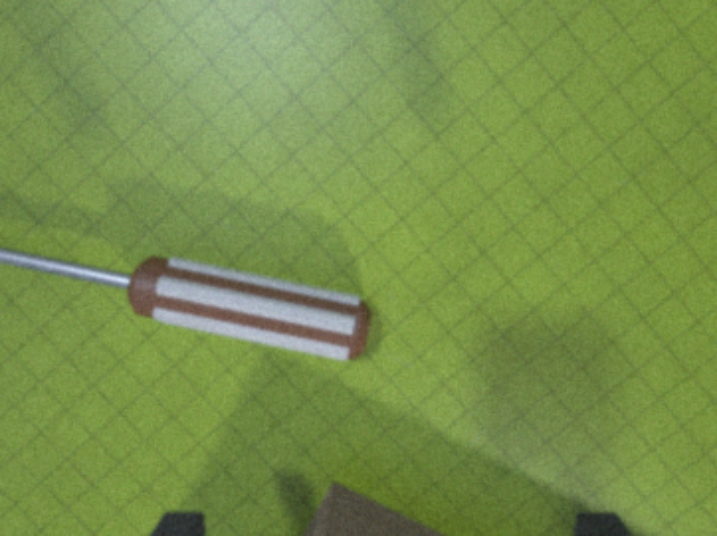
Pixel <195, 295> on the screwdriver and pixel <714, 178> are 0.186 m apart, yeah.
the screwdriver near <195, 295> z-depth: 0.181 m
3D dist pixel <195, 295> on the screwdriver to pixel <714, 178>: 0.186 m
